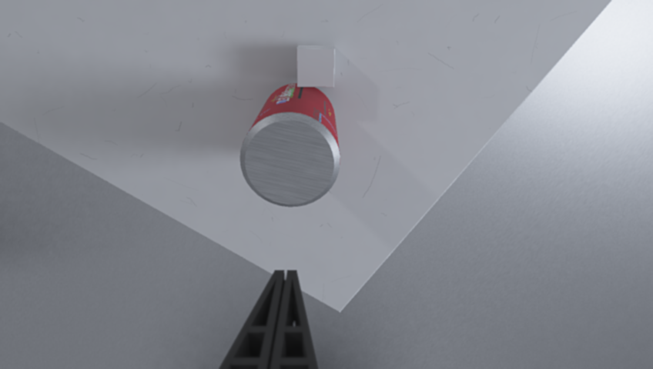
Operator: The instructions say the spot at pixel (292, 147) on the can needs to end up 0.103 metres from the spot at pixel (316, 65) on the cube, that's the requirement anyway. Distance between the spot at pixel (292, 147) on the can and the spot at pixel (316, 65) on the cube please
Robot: Looks like 0.101 metres.
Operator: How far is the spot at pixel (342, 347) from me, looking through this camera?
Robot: 1.459 metres.
